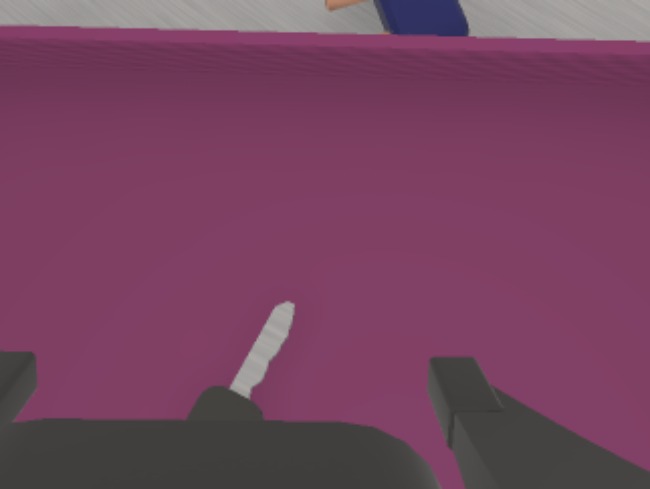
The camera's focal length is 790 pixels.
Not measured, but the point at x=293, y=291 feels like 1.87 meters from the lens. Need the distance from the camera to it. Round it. approx. 0.23 meters
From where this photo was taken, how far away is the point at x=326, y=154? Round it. approx. 0.25 meters
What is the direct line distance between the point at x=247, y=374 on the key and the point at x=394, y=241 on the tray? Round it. approx. 0.06 meters
